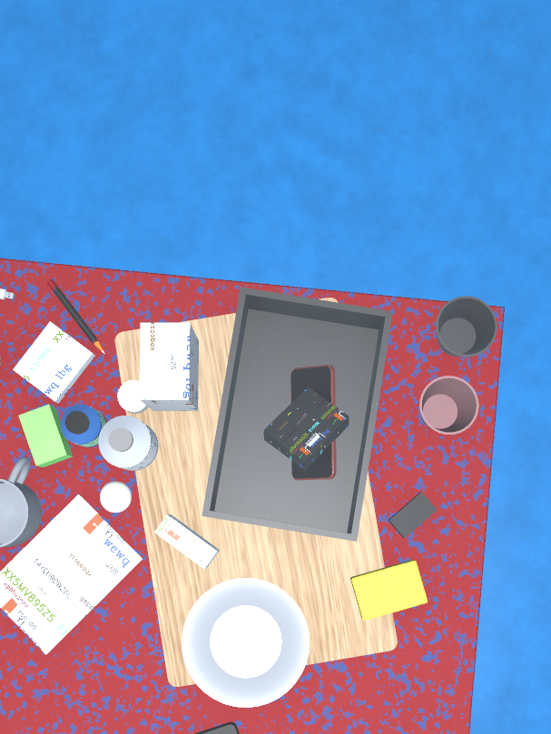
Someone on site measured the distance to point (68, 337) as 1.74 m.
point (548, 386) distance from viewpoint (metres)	2.65
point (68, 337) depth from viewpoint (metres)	1.74
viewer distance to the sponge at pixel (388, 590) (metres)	1.69
